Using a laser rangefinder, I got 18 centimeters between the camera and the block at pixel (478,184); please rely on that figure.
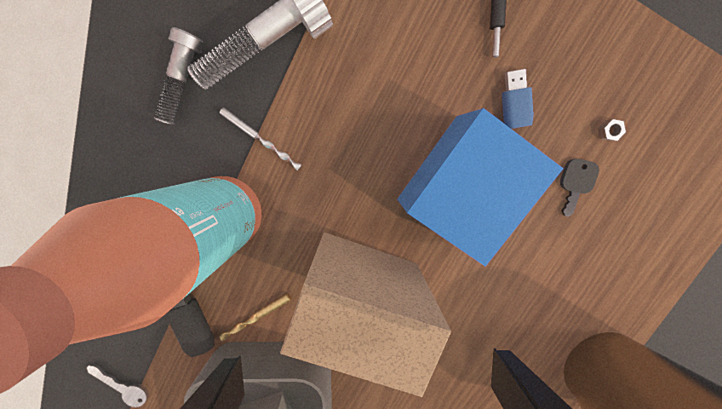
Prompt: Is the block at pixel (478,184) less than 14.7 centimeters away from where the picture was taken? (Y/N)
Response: N

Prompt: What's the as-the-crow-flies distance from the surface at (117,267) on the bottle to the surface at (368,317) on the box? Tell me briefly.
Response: 9.9 centimeters

